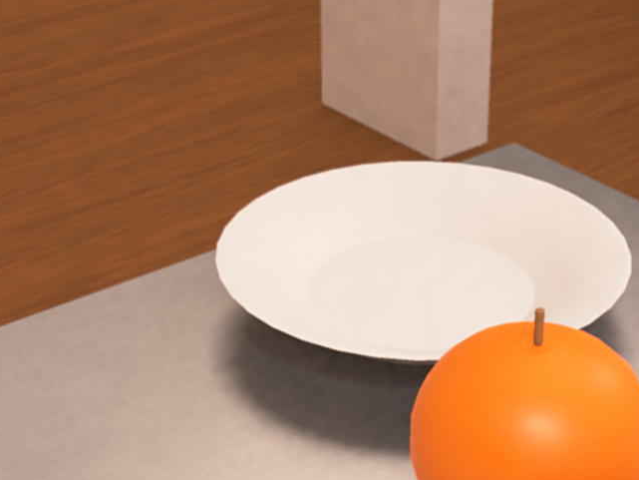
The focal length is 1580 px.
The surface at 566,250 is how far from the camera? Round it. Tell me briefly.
55 cm, roughly.
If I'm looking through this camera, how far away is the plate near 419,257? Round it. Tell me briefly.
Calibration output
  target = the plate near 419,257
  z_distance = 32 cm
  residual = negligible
The depth is 32 cm.
